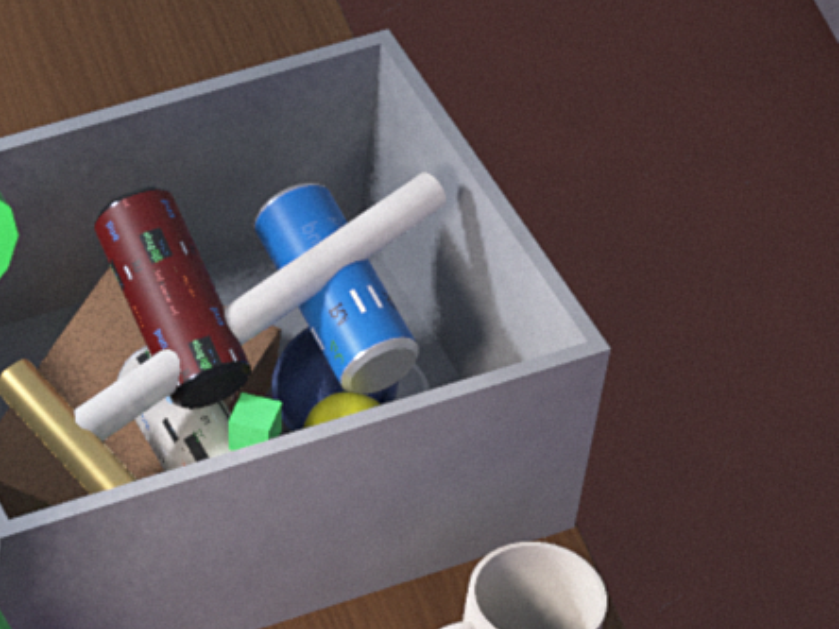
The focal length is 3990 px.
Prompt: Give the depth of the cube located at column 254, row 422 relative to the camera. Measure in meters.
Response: 2.41 metres.

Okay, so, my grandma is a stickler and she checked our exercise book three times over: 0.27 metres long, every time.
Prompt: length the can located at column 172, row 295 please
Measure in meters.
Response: 0.14 metres.

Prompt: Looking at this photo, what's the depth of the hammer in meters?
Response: 2.41 metres.

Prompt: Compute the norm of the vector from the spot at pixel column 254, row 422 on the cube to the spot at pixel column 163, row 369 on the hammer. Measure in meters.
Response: 0.06 metres.

